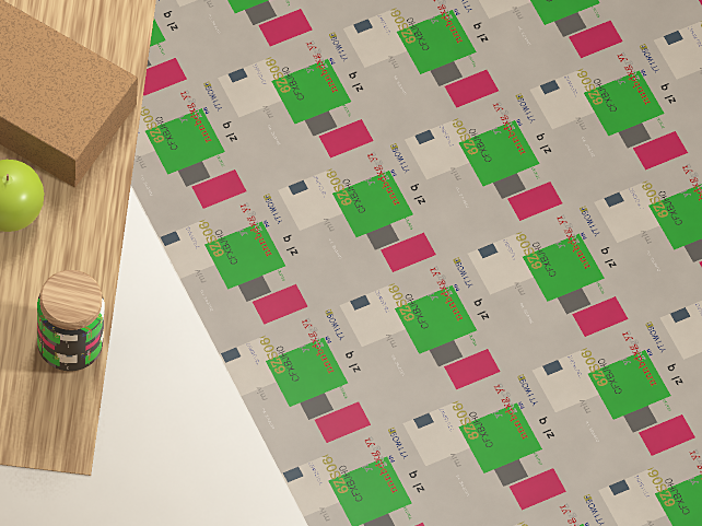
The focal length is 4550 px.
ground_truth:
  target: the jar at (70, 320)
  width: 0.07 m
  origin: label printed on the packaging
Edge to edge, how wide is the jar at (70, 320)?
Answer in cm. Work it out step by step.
Real span ≈ 7.0 cm (as stated)
There's nothing to calculate: the width is 7.0 cm.
